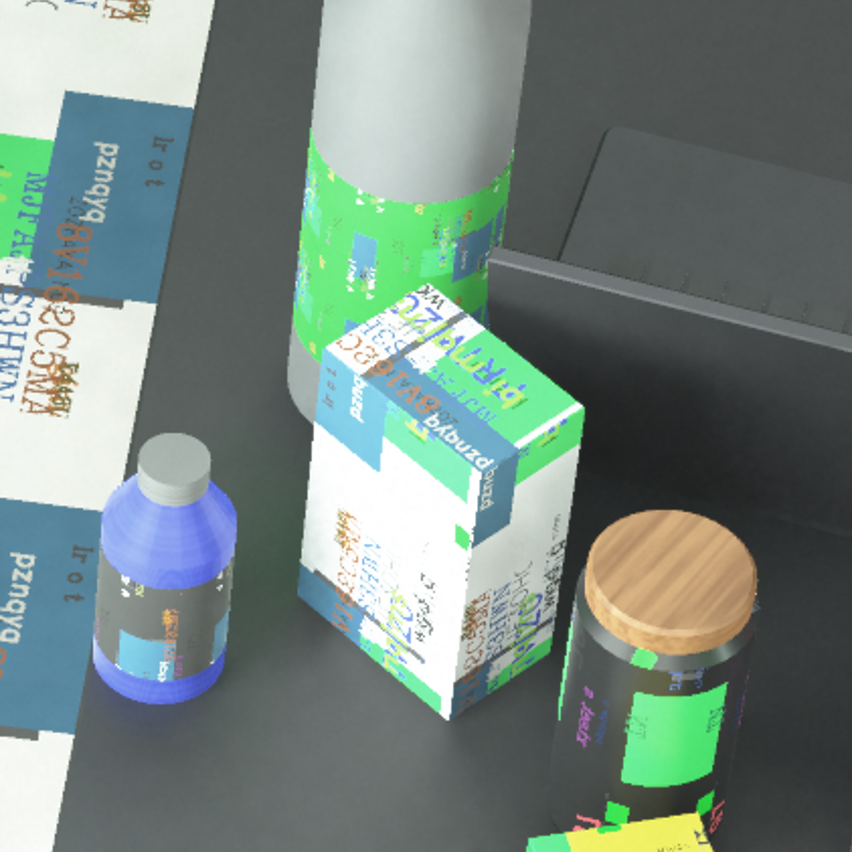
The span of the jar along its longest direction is 0.13 meters.
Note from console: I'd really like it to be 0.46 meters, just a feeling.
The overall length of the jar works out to 0.13 meters.
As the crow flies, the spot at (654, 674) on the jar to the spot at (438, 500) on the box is 0.13 meters.
